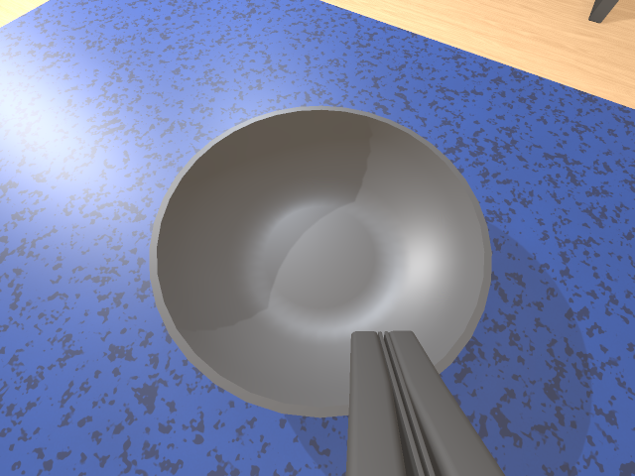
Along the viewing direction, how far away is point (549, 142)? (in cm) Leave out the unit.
19.7
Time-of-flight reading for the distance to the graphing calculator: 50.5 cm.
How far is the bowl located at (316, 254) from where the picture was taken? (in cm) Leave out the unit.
15.7
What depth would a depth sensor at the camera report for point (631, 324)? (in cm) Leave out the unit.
14.6
